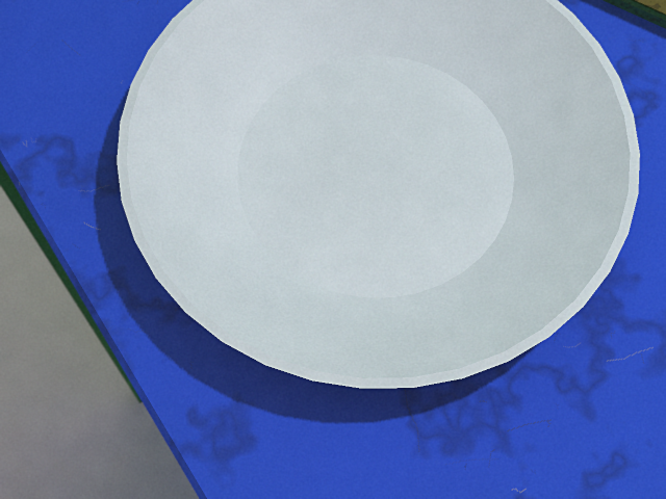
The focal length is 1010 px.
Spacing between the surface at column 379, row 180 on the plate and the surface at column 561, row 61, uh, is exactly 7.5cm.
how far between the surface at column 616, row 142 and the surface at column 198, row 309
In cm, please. It comes to 14.5cm.
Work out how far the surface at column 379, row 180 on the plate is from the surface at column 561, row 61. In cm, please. From what you told me, 7.5cm.
